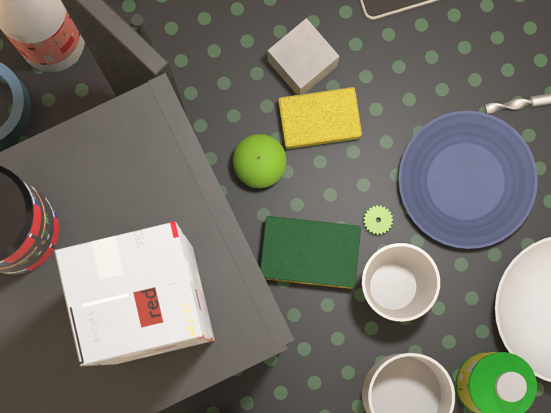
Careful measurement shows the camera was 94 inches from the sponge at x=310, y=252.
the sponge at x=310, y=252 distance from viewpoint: 94 inches
